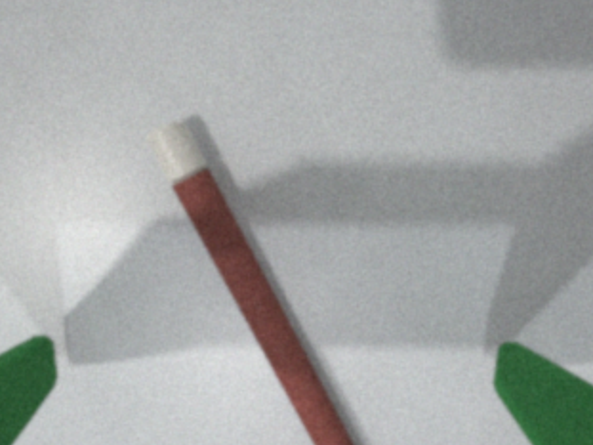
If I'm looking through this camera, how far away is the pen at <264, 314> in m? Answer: 0.099
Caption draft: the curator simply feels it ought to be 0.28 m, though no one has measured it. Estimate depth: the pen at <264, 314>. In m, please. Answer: 0.099
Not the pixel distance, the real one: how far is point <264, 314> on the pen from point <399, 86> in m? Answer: 0.061
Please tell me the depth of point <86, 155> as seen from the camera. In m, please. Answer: 0.097
